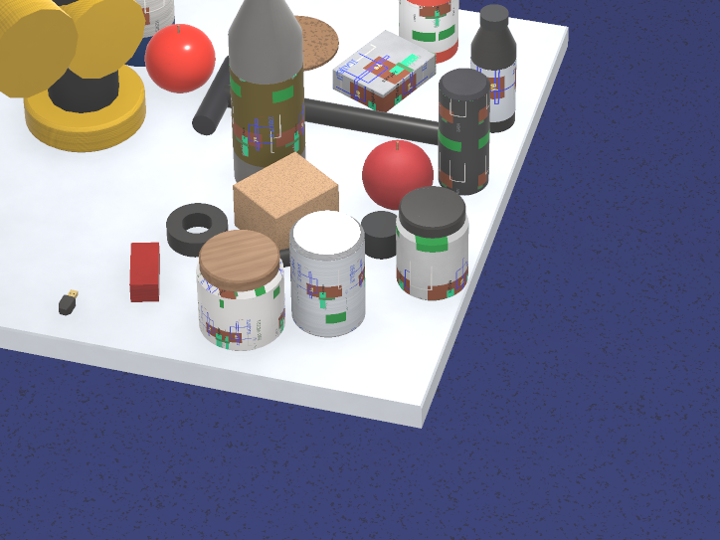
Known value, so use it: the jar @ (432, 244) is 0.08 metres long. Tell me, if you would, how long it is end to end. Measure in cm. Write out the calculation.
Physical size = 8.0 cm (as stated)
So the length is 8.0 cm.
